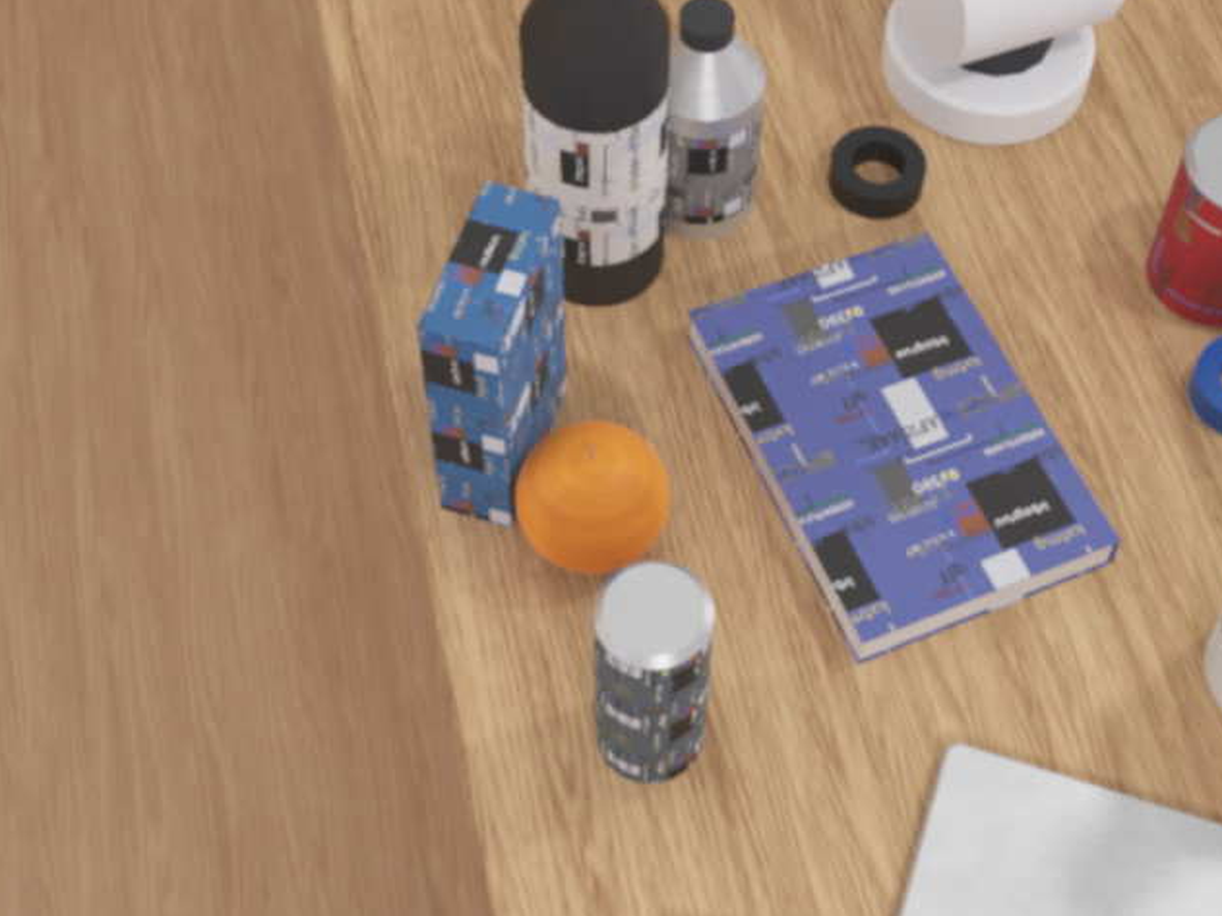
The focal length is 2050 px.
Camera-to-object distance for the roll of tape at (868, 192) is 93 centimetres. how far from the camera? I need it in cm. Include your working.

Distance = 93.0 cm (from the question)
No estimate is needed, so the answer is 93.0 cm.
